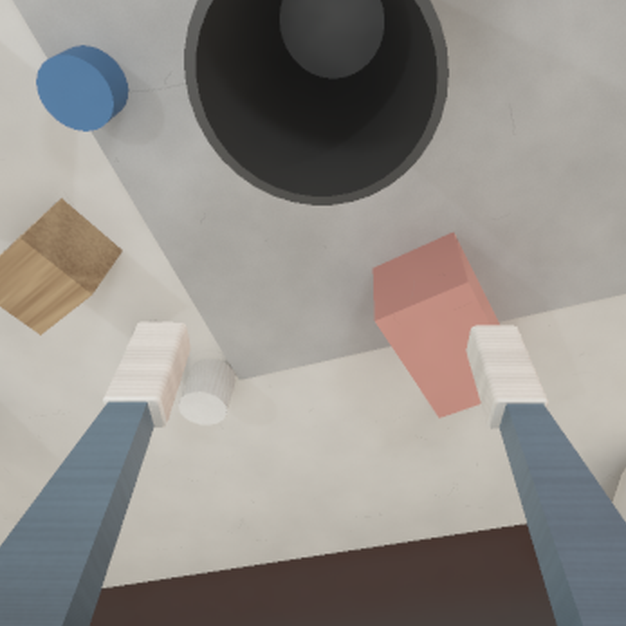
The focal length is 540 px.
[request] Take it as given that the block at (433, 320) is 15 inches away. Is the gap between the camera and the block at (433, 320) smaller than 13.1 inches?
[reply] No.
